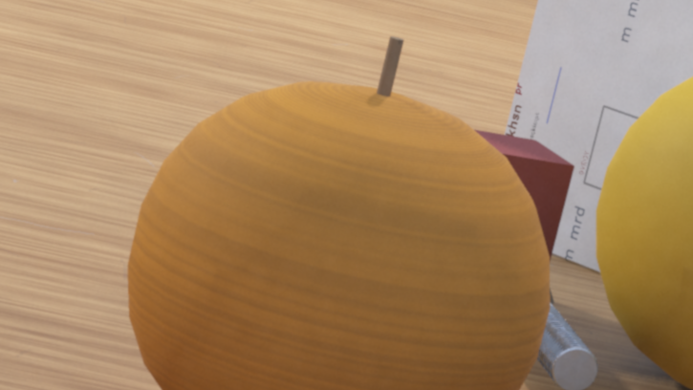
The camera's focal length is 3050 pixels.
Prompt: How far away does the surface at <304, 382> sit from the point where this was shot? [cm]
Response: Approx. 50.6 centimetres.

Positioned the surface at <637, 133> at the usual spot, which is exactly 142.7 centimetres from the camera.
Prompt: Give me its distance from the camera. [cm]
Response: 142.7 centimetres.

